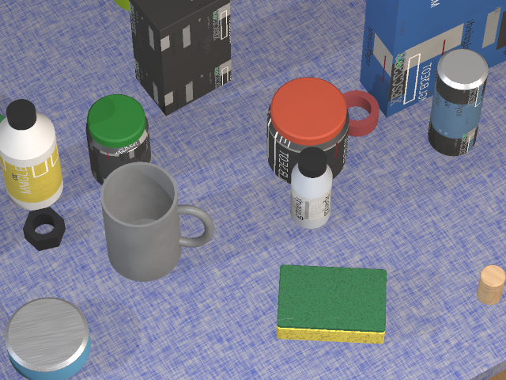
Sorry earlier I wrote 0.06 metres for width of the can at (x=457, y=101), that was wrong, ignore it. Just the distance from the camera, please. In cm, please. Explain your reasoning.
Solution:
True size ≈ 5.2 cm
Opposite edges: (433, 98), (482, 106)
Apparent size = sqrt((482 - 433)^2 + (106 - 98)^2) = 50 px
Focal length ≈ 1840 px
Depth = focal length * true size / apparent size = 1840 * 5.2 / 50 = 191.4 cm
